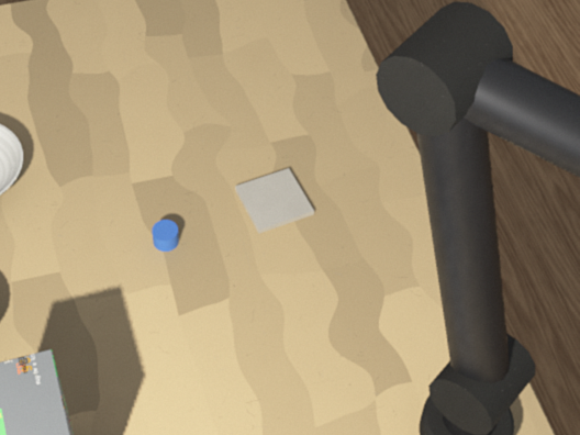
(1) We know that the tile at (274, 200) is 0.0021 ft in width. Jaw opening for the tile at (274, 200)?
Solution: That 0.0021 ft doesn't fit this picture. I'd estimate 0.2 ft.
